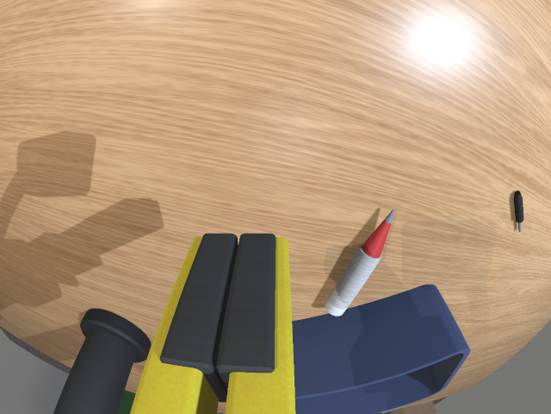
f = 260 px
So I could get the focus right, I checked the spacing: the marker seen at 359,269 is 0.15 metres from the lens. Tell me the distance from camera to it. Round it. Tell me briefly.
The depth of the marker seen at 359,269 is 0.15 metres.
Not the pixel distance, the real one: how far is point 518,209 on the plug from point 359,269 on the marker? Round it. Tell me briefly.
Going straight from point 518,209 on the plug to point 359,269 on the marker covers 0.15 metres.
